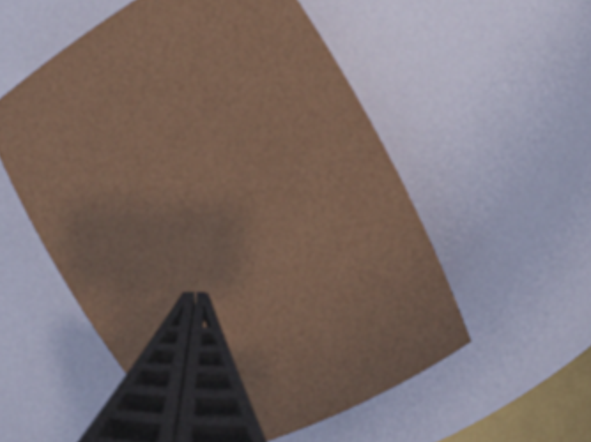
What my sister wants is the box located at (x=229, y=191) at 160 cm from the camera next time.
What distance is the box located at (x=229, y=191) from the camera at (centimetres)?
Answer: 16.1 cm.
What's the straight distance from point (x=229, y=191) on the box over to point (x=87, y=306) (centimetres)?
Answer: 8.9 cm.
